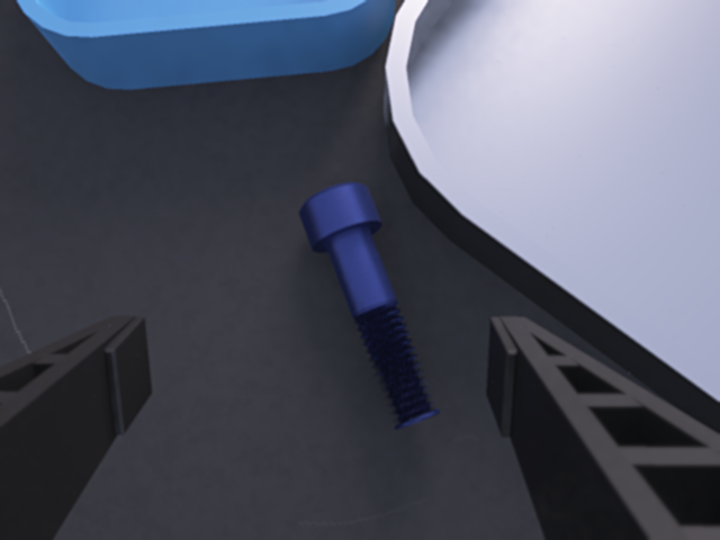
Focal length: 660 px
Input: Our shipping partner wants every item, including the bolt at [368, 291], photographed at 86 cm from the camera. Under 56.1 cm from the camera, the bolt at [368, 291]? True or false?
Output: true
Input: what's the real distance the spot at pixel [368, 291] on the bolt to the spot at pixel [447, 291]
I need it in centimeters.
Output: 2.5 cm
